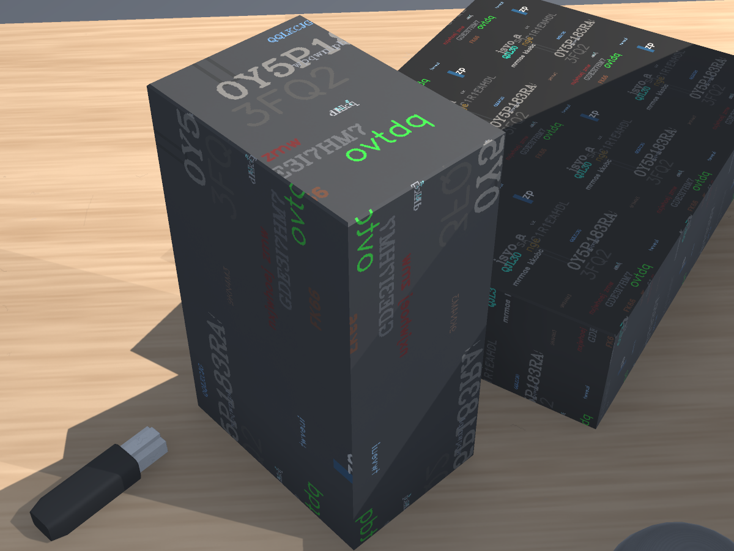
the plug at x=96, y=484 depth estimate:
16.8 inches
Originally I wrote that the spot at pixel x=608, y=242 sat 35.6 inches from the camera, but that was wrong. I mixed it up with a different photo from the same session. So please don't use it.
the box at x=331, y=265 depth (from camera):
12.9 inches
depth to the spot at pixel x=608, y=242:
18.2 inches
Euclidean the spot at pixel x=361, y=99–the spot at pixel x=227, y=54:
2.1 inches
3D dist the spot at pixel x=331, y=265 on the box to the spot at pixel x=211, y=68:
3.4 inches
